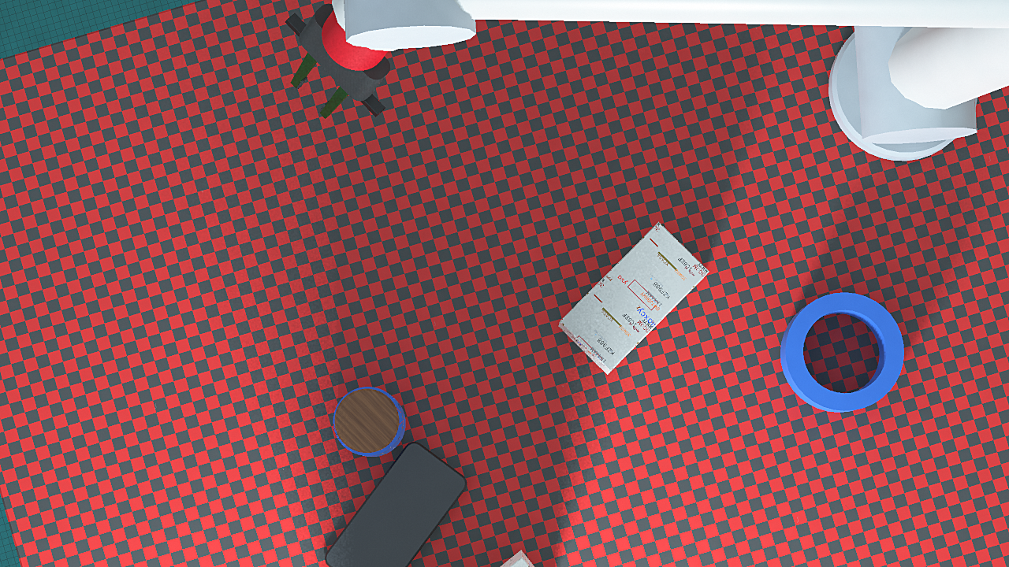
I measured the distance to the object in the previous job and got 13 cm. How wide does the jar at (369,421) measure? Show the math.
Depth ~ 241.3 cm
Endpoints: (333, 421), (405, 421)
Span in the image = 405 - 333 = 72 px
Focal length ~ 2700 px
Actual span = depth * span in the image / focal length = 241.3 * 72 / 2700 = 6.4 cm
